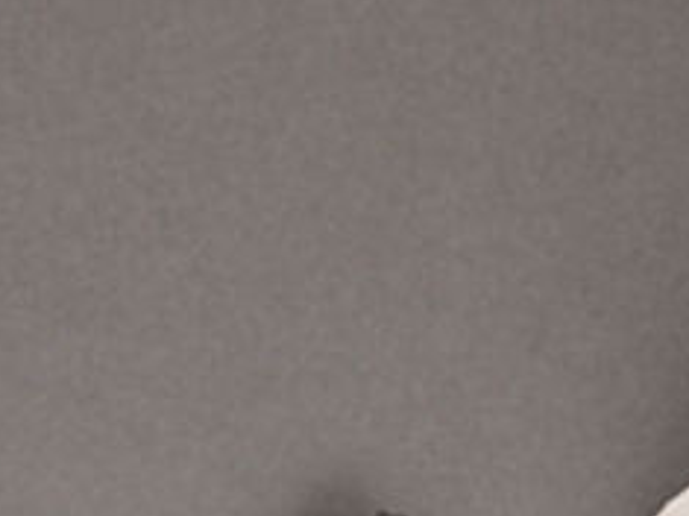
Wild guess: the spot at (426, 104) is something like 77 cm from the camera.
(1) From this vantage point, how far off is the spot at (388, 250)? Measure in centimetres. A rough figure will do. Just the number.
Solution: 18
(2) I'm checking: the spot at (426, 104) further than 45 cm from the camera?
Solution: No
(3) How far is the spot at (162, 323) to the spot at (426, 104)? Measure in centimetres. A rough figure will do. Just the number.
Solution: 7
